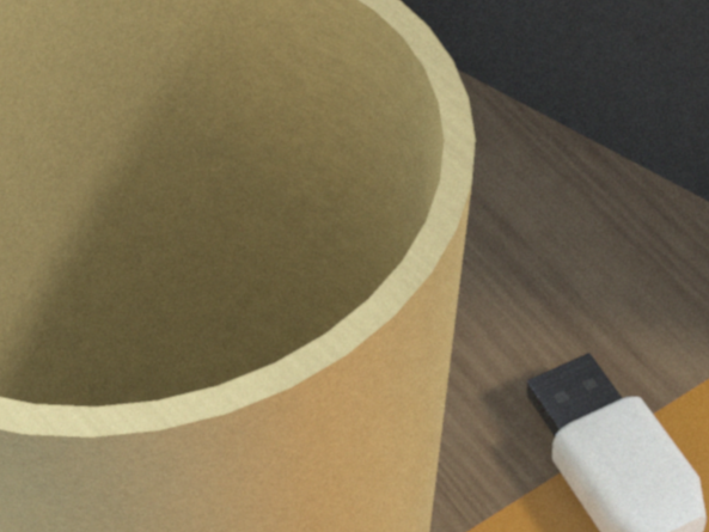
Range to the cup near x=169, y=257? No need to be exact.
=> 19 centimetres.
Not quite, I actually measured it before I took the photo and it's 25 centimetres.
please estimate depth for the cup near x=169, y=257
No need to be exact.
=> 25 centimetres.
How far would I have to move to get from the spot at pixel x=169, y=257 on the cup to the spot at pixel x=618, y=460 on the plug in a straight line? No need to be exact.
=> 10 centimetres.
